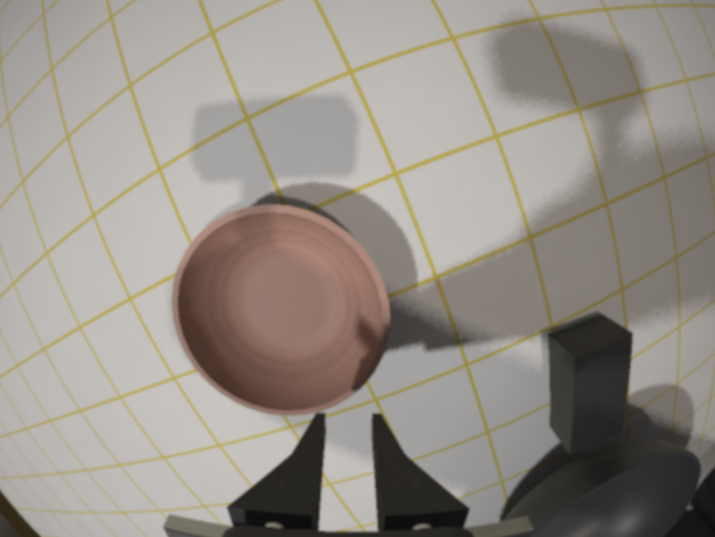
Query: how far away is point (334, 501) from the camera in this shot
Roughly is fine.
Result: The depth is 20 centimeters.
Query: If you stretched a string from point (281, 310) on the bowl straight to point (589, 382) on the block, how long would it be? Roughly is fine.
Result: 16 centimeters
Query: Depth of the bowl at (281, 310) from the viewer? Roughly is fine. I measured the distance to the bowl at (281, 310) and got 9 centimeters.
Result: According to the information above, 9 centimeters.
